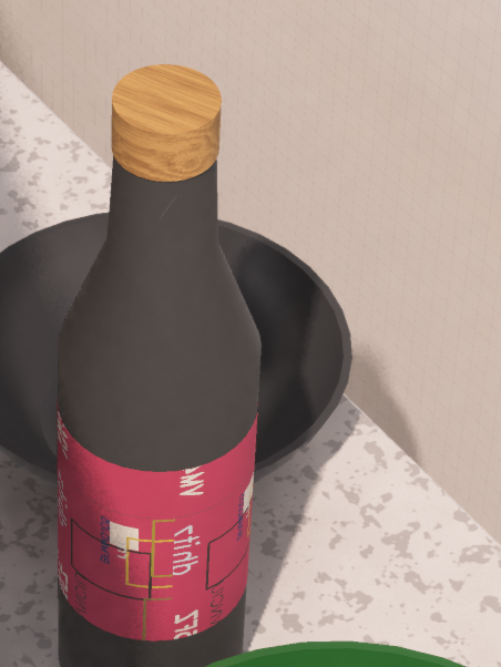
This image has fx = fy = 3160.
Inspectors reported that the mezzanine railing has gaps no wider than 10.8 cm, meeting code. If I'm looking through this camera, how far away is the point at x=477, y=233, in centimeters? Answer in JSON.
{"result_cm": 121.9}
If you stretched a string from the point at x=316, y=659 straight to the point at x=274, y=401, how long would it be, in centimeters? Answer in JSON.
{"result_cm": 16}
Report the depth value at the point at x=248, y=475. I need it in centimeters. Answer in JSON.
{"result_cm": 95.1}
